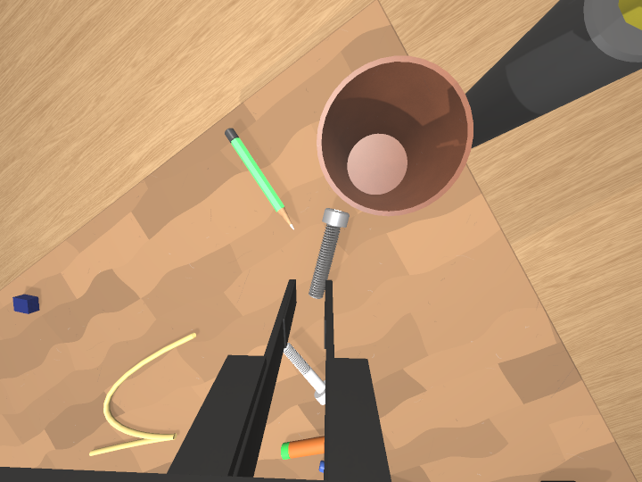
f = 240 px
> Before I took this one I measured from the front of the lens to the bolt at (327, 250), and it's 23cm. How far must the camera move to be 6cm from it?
That would be 17cm.
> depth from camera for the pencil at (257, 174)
It's 23.7cm away.
